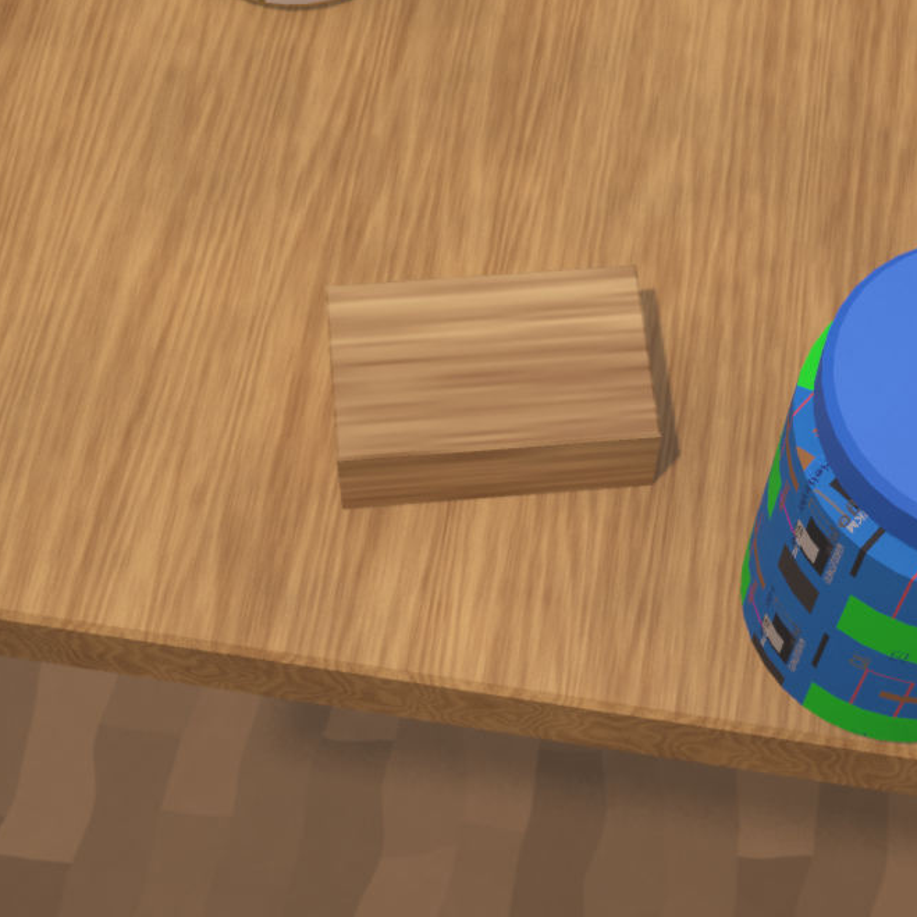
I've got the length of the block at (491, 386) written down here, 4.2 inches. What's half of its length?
2.1 inches
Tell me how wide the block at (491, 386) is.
Approximately 3 inches
